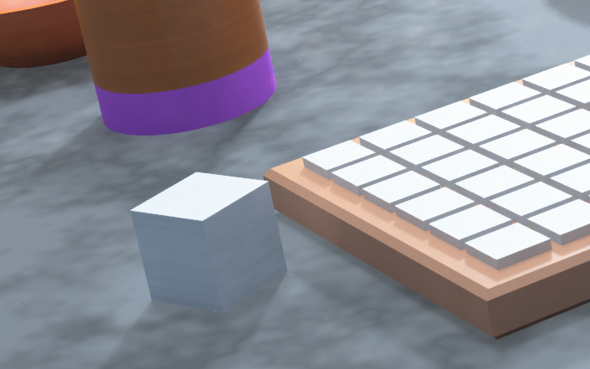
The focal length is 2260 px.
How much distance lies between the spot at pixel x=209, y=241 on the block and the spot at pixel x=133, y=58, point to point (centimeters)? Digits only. 15.9
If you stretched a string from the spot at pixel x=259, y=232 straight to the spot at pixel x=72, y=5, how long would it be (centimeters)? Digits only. 23
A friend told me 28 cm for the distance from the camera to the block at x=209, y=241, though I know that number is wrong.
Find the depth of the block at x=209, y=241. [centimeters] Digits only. 60
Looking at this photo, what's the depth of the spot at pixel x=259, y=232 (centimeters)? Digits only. 61.4
